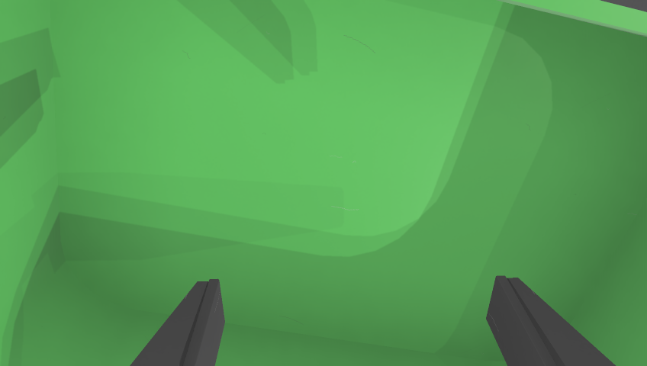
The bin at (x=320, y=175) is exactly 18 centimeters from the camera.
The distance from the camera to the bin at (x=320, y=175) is 18 centimeters.
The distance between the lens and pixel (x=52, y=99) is 16.2 centimeters.
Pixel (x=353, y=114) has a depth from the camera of 16.9 centimeters.
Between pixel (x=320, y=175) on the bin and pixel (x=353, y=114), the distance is 2.8 centimeters.
